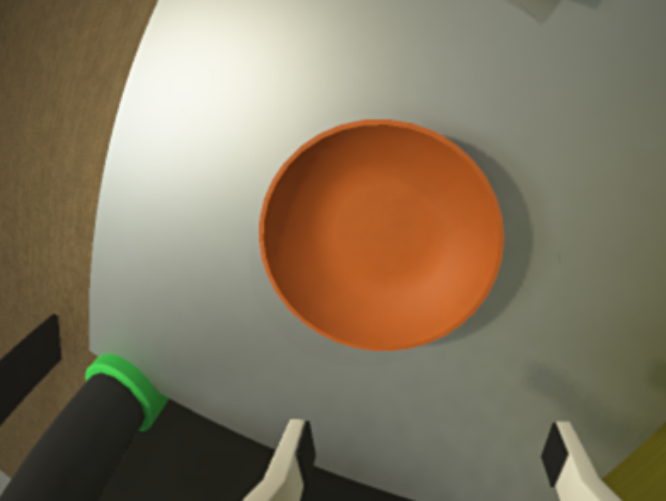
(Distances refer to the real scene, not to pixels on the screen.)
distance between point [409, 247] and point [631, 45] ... 203 millimetres
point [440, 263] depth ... 240 millimetres
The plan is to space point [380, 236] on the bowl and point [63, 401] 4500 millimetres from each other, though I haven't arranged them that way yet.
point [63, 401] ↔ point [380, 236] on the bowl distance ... 2387 millimetres
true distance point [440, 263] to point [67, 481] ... 326 millimetres
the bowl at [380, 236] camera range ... 244 millimetres
